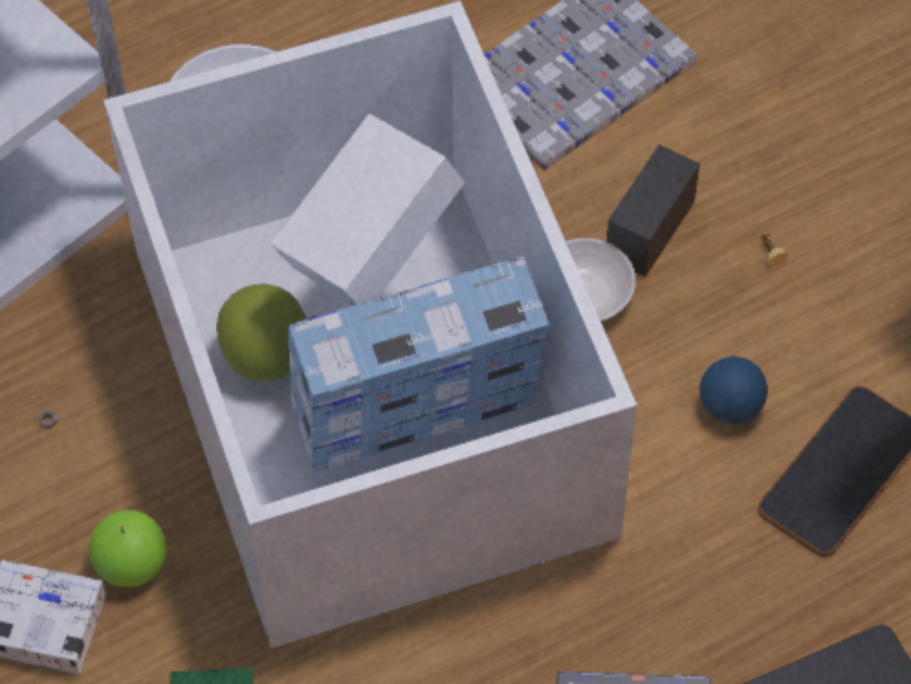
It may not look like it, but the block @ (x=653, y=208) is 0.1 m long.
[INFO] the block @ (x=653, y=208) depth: 2.2 m
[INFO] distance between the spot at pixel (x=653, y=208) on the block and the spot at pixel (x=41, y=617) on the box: 0.6 m
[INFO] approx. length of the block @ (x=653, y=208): 0.1 m
